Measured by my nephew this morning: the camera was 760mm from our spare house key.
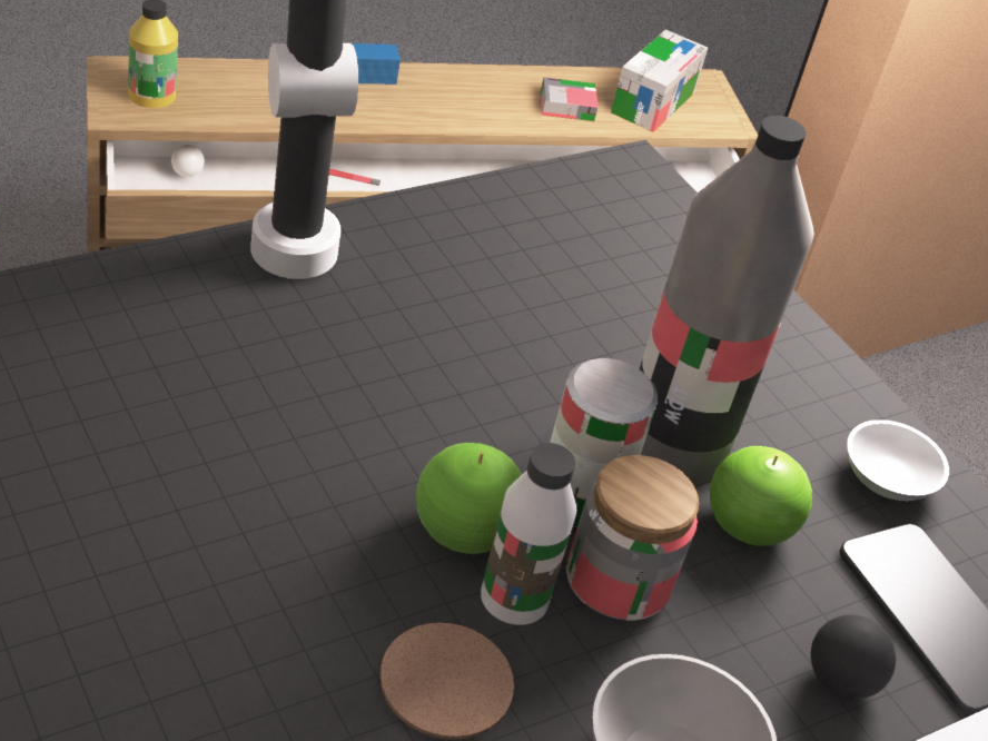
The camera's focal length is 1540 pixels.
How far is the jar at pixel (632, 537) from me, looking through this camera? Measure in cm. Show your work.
True size ≈ 7.5 cm
Edge pixels: (581, 517), (685, 557)
Apparent size = sqrt((685 - 581)^2 + (557 - 517)^2) = 111 px
Distance from the camera = focal length * true size / apparent size = 1540 * 7.5 / 111 = 104.1 cm
